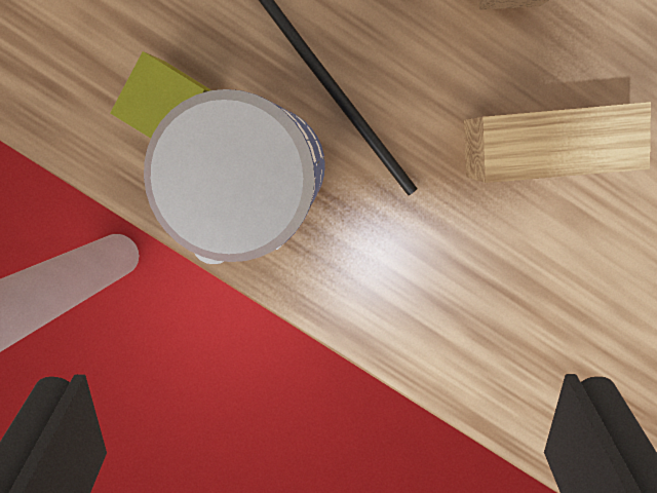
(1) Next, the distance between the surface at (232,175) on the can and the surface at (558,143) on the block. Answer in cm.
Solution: 16.7 cm
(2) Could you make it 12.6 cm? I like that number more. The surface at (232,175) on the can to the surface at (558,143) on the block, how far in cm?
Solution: 16.7 cm
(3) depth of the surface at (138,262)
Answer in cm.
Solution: 122 cm
